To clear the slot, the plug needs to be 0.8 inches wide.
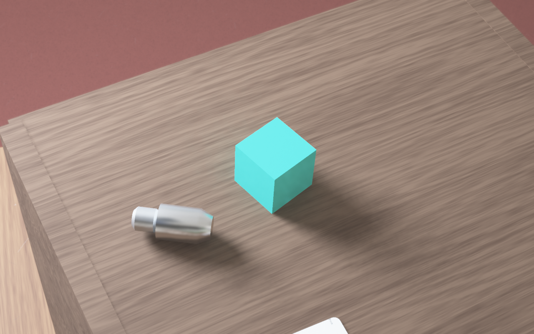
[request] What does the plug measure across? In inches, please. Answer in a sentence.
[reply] I'd put it at 0.7 inches.
